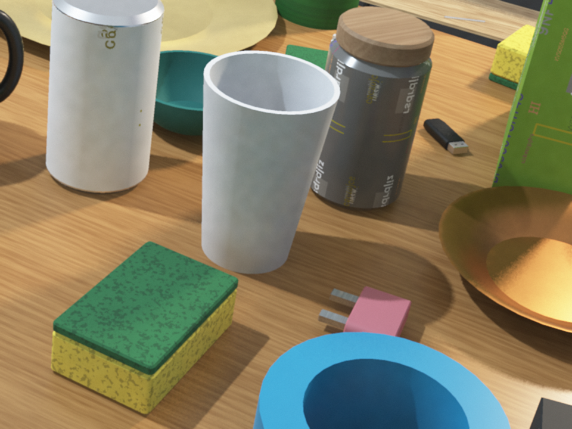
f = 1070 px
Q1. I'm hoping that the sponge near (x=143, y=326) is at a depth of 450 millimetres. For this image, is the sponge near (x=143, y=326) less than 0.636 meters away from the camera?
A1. yes

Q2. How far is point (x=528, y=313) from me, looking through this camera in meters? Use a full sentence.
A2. The scene depth at point (x=528, y=313) is 0.618 meters.

